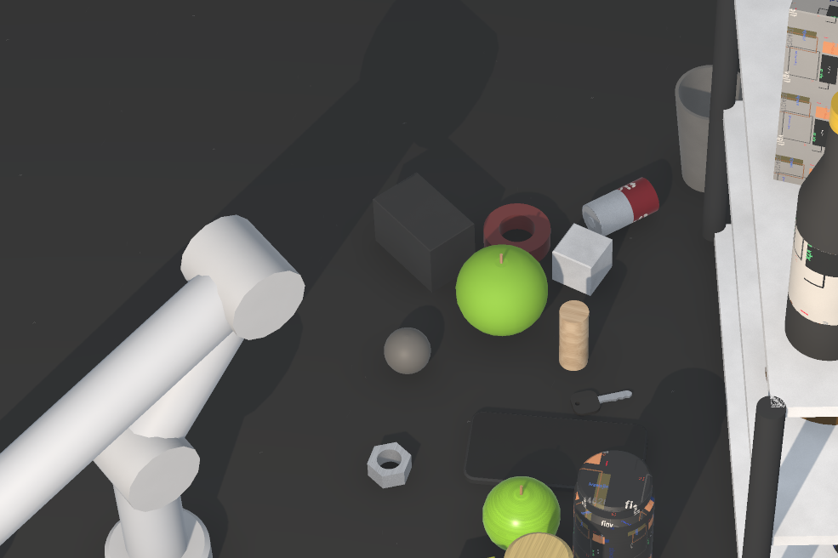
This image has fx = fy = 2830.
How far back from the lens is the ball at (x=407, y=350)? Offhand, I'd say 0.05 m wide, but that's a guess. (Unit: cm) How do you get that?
Actual span ~ 3.9 cm
Edges: (384, 350), (430, 350)
Span in the image = 430 - 384 = 46 px
Depth = focal length * actual span / span in the image = 2830 * 3.9 / 46 = 239.9 cm
